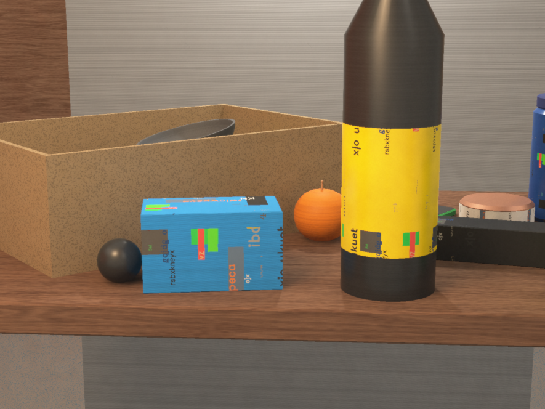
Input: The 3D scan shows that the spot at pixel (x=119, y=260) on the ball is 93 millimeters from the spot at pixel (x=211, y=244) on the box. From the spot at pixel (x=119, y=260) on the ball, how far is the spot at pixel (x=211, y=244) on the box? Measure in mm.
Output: 93 millimeters.
